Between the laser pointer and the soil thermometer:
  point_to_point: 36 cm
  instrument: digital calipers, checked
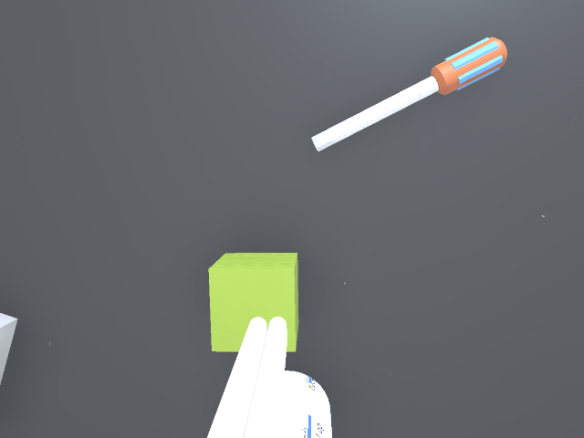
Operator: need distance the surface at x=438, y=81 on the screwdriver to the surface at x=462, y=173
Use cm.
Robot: 5.6
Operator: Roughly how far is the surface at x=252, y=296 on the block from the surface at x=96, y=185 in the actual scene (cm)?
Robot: 12.5
